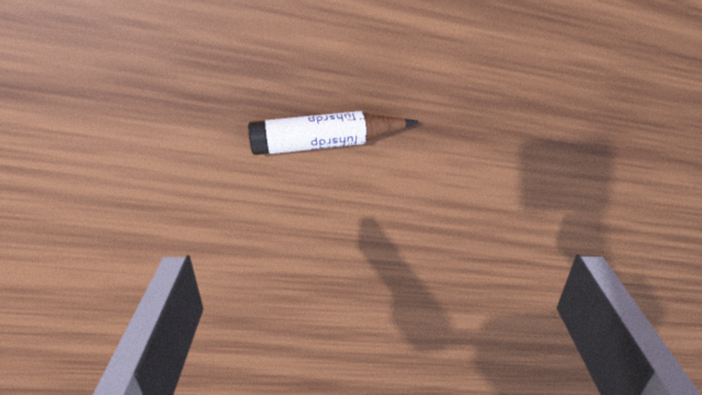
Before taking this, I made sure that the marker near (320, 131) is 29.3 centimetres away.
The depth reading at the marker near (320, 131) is 29.3 centimetres.
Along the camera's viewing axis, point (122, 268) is 33.1 centimetres out.
